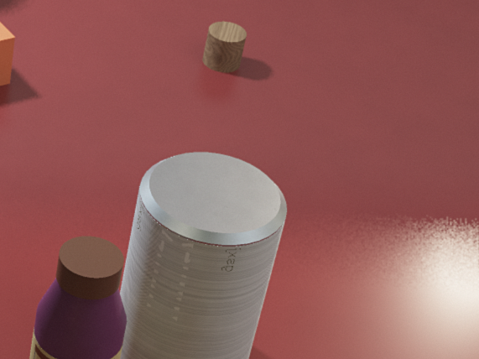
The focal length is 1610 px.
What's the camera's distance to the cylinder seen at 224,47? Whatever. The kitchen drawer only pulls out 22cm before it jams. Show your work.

Actual size ≈ 2.5 cm
Edge pixels: (205, 43), (242, 50)
Size in the image = √((242 − 205)² + (50 − 43)²) = 38 px
Depth = focal length × actual size ÷ size in the image = 1610 × 2.5 ÷ 38 = 105.9 cm
